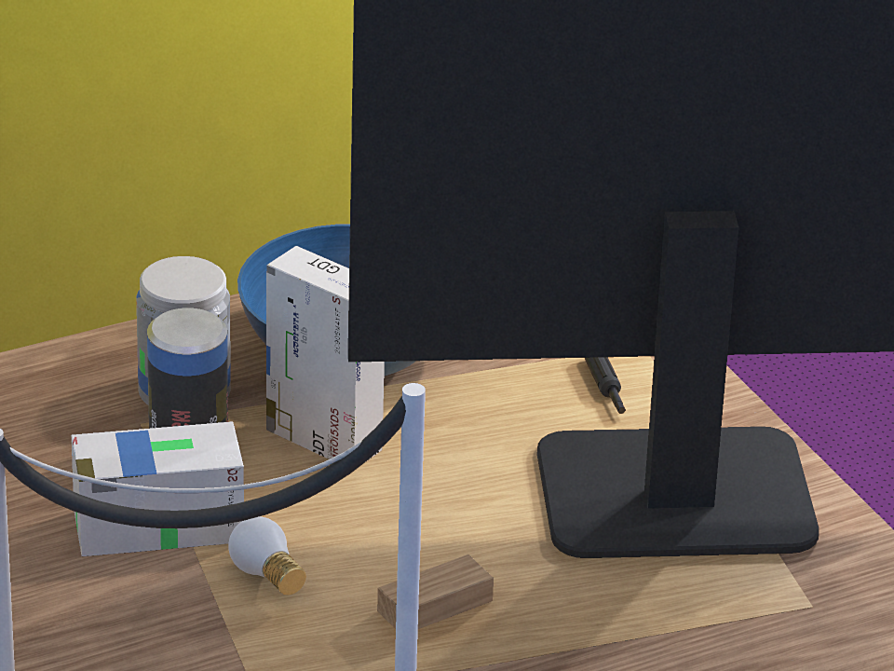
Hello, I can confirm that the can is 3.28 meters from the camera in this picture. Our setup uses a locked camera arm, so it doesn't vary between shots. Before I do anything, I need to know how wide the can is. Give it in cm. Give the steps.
Distance ≈ 328.0 cm (from the question)
Opposite edges: (148, 368), (226, 366)
Size in the image = √((226 - 148)² + (368 - 366)²) = 78 px
Focal length ≈ 3550 px
Physical size = distance × size in the image / focal length = 328.0 × 78 / 3550 = 7.2 cm
